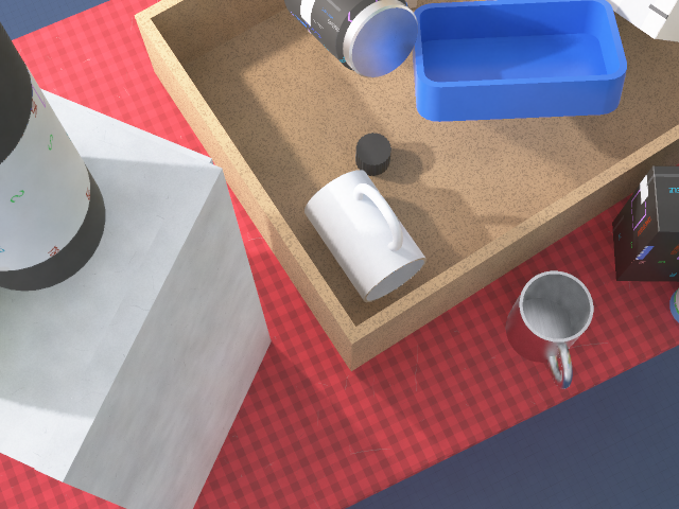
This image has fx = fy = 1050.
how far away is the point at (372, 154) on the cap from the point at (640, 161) My estimate is 270mm.
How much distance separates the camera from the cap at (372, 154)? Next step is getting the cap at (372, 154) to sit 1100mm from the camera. Its depth is about 1094mm.
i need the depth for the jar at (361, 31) About 967mm.
